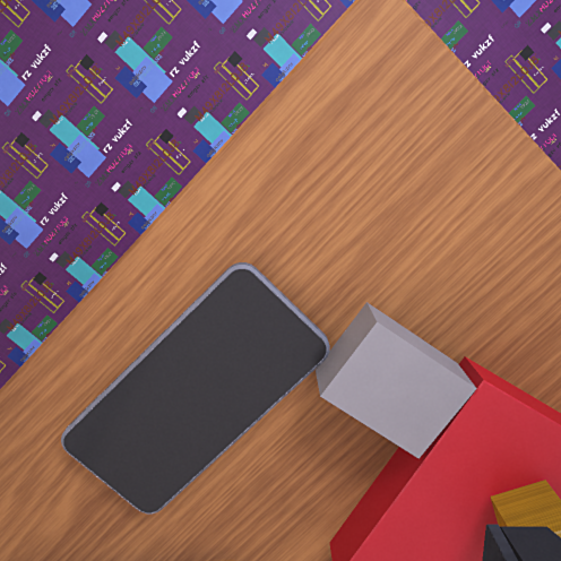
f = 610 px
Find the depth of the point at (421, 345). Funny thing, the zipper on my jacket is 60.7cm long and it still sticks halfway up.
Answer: 32.4cm from the camera.
